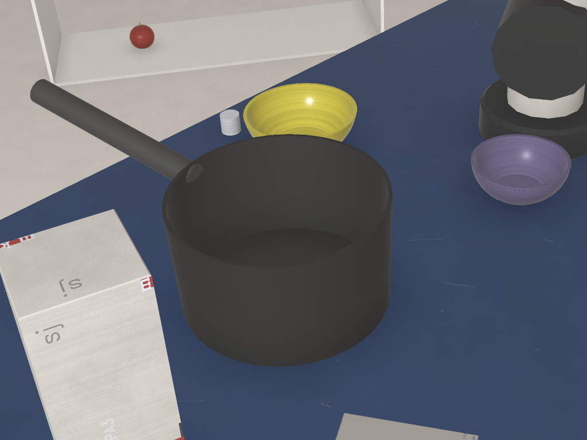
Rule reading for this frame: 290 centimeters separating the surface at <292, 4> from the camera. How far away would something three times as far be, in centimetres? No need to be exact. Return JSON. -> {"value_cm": 870}
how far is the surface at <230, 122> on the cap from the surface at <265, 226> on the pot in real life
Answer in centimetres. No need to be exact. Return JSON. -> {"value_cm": 18}
